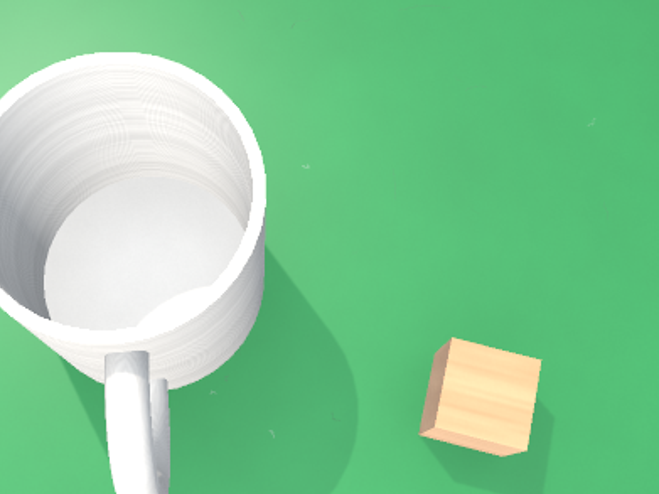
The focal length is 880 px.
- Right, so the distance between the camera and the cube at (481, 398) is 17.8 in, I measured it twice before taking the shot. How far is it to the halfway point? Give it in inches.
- Going by the figure you gave, it's 8.9 in.
